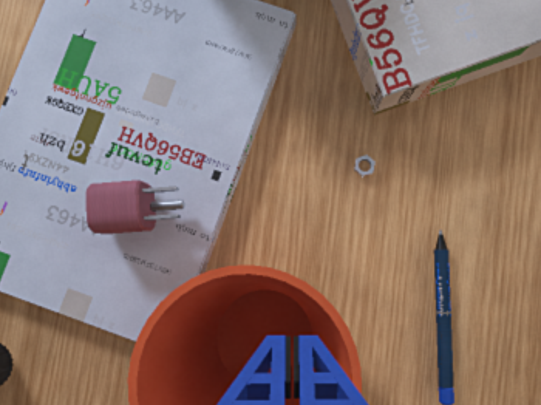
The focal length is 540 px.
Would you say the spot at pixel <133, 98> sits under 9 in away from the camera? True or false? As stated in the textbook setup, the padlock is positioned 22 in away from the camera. False.
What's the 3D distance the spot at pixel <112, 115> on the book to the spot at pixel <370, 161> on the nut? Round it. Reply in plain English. 5 in or so.
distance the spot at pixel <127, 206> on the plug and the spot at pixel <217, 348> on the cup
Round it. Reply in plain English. Estimated: 3 in.
